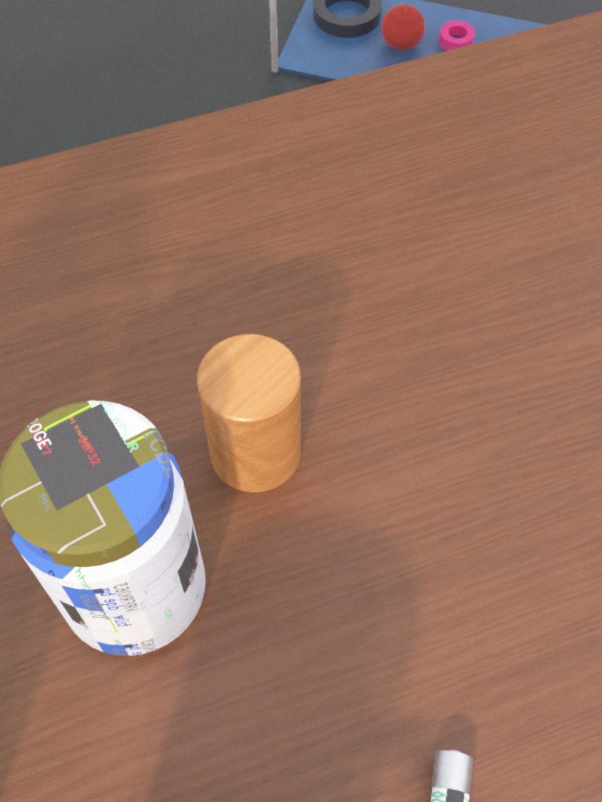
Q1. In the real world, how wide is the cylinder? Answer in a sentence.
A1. For the cylinder, the width is 39 mm.

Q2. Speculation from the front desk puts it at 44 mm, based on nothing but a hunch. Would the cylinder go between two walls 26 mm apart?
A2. no

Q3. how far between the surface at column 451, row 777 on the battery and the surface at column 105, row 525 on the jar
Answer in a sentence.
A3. In the real scene, the surface at column 451, row 777 on the battery and the surface at column 105, row 525 on the jar are separated by 161 mm, point to point.

